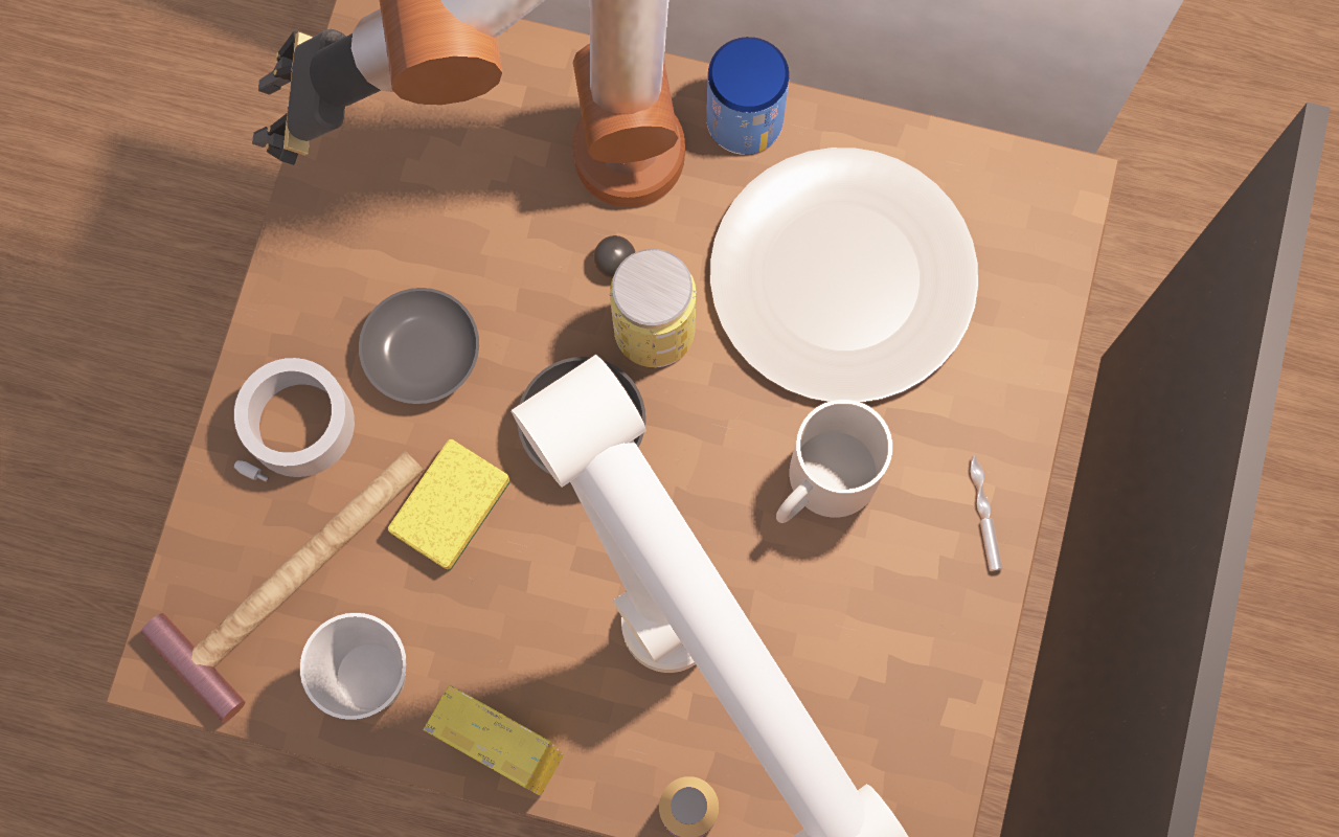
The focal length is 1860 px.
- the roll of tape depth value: 170 cm
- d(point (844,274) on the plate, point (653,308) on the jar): 23 cm
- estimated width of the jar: 7 cm
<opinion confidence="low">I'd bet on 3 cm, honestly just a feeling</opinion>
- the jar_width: 7 cm
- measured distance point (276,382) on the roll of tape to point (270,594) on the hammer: 20 cm
